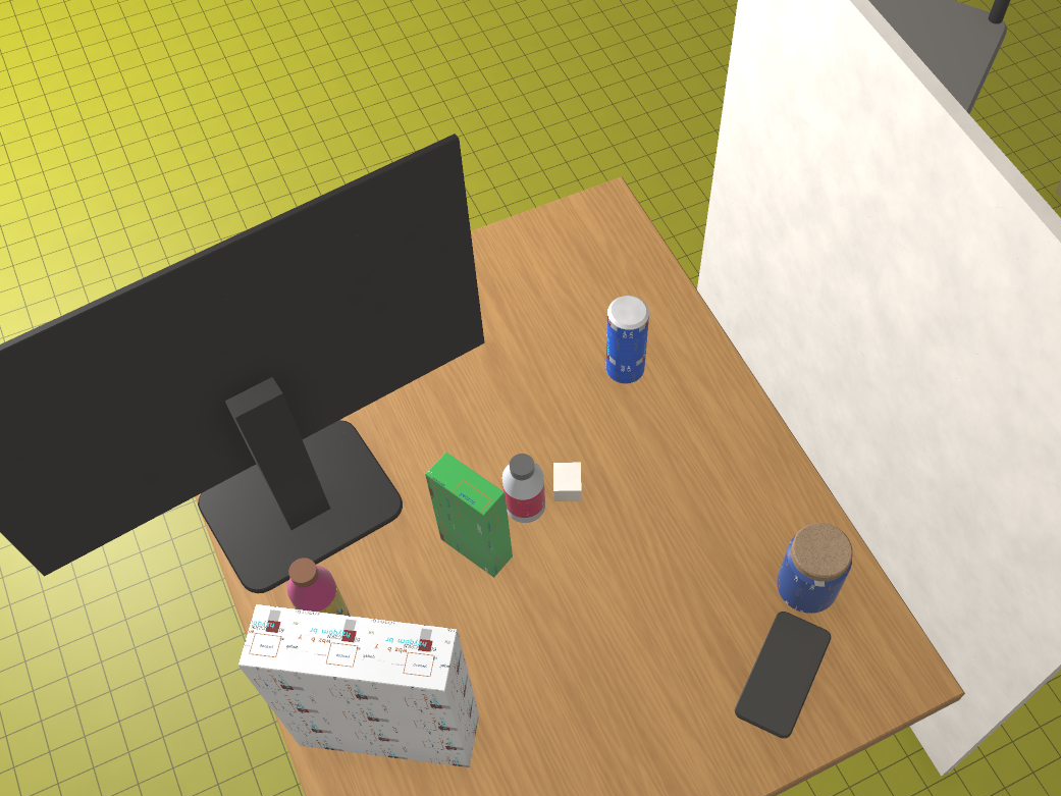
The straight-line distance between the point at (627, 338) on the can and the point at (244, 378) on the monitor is 0.49 meters.
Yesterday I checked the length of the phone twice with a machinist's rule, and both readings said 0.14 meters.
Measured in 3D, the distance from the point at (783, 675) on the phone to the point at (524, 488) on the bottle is 0.38 meters.
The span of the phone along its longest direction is 0.14 meters.
